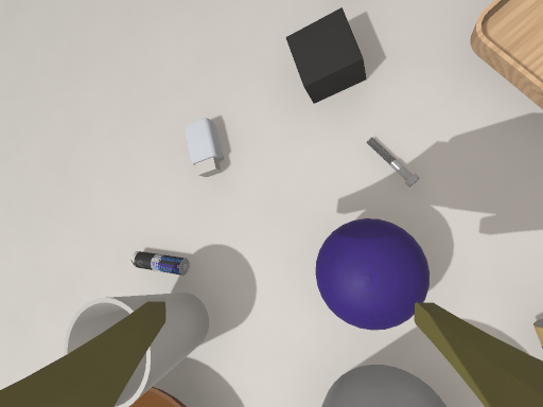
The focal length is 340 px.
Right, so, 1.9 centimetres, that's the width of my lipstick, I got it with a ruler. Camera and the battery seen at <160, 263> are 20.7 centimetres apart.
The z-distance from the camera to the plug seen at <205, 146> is 20.1 centimetres.
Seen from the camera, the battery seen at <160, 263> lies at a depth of 20.7 centimetres.
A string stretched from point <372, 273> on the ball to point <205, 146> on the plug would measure 12.2 centimetres.
